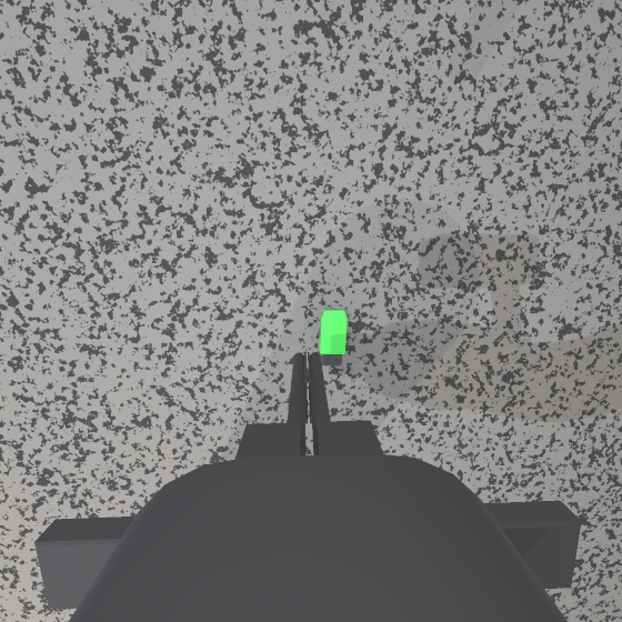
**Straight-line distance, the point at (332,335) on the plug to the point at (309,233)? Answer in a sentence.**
That's roughly 69 mm.

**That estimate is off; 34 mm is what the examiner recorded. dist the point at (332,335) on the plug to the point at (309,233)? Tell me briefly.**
Based on your figure, 34 mm.

